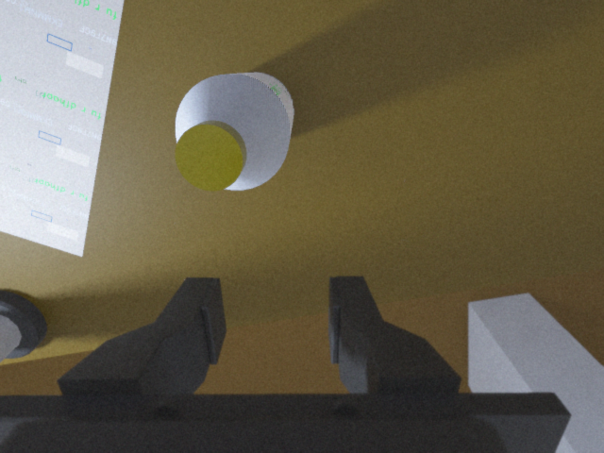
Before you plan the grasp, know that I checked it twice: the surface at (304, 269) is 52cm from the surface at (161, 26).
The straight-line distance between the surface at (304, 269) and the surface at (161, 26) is 52cm.
